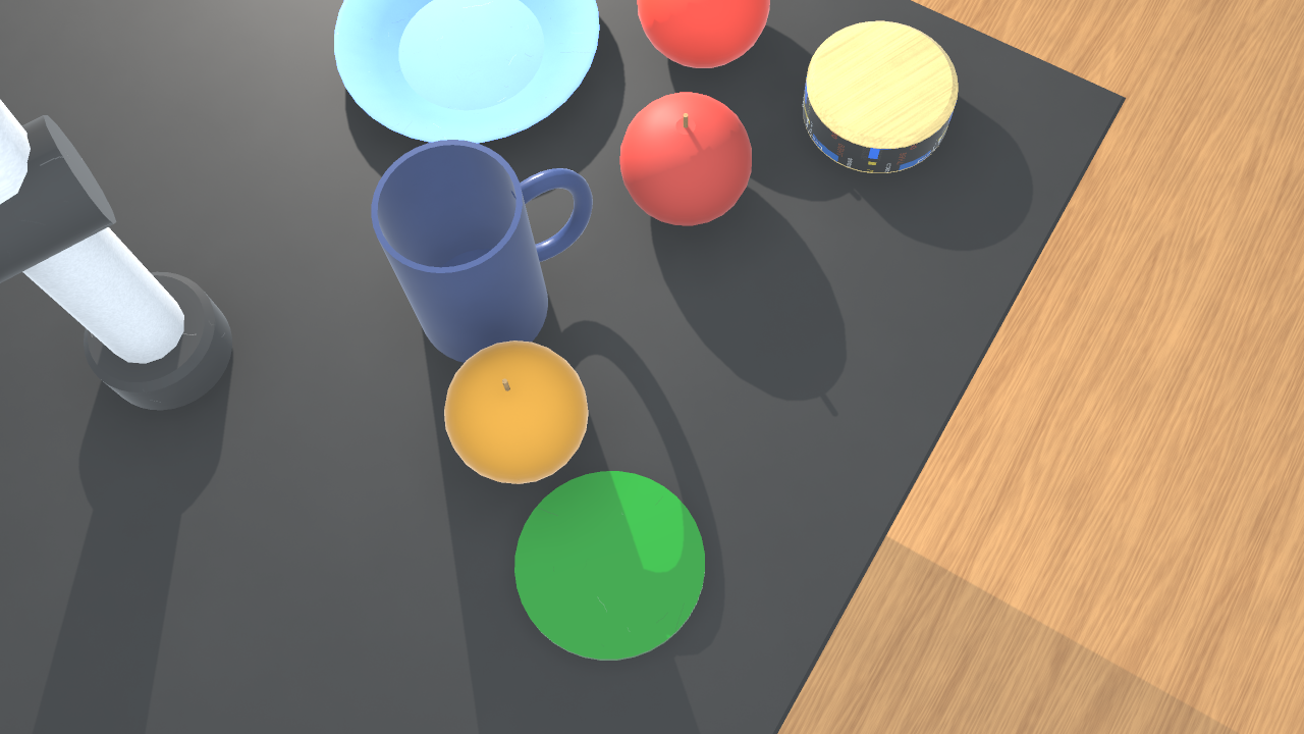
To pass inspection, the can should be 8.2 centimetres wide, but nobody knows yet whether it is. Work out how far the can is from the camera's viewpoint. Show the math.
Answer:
Real span: about 8.3 cm
Opposite edges: (805, 86), (954, 108)
Span in the image = sqrt((954 - 805)^2 + (108 - 86)^2) = 151 px
Focal length: about 1240 px
Depth = focal length * real span / span in the image = 1240 * 8.3 / 151 = 68.2 cm
